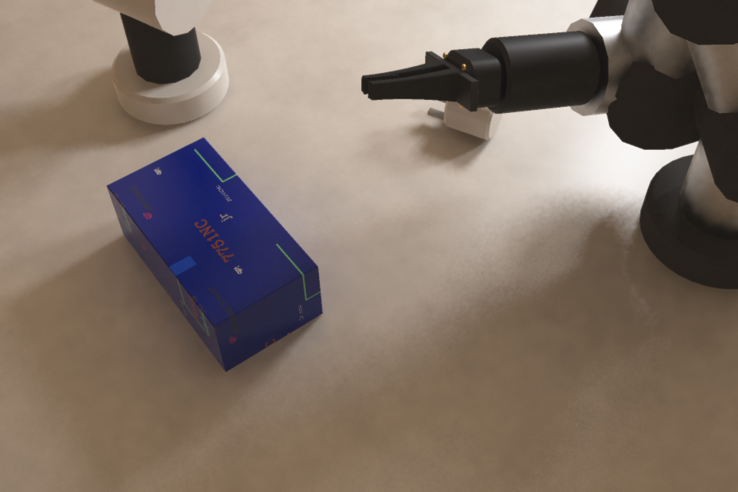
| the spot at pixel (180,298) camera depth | 75.1 centimetres. |
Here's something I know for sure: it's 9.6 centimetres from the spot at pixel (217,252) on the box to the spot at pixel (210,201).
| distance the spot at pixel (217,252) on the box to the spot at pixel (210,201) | 9.6 centimetres. |
